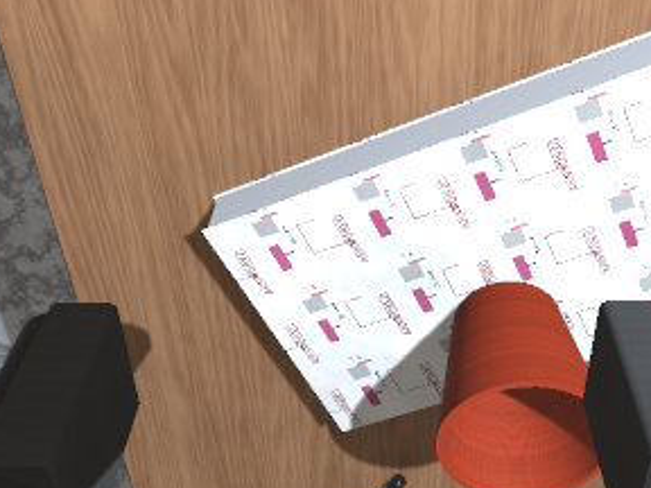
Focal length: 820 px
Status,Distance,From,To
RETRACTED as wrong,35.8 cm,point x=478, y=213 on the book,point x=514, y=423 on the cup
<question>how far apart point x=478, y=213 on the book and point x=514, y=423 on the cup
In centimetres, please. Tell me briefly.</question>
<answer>Around 11.1 cm, point to point.</answer>
